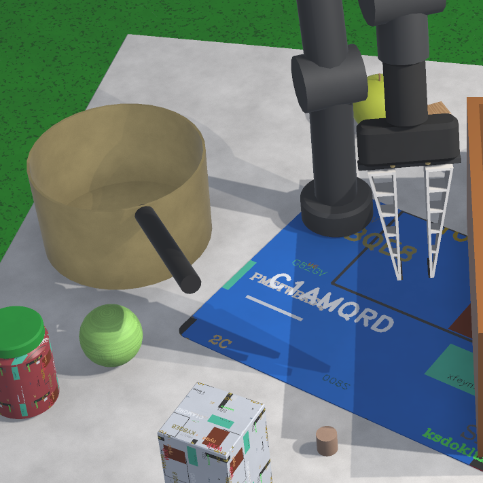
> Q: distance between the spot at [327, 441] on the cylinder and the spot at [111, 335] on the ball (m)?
0.26 metres.
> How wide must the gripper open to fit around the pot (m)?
0.19 metres.
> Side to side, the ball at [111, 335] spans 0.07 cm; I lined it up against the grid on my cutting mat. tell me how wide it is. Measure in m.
It looks closer to 0.07 metres, so I'd double-check that 0.07 cm.
